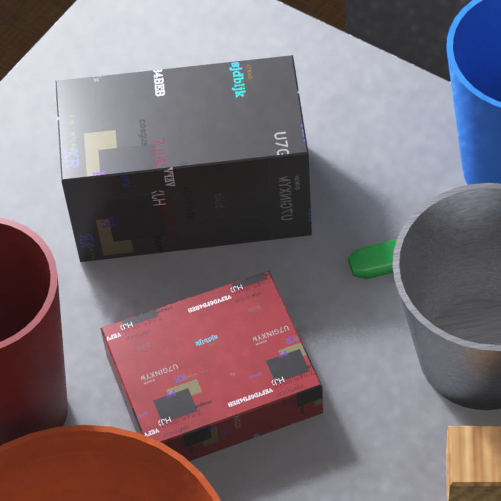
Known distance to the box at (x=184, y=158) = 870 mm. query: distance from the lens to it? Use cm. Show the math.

Distance = 87.0 cm (from the question)
So the depth is 87.0 cm.
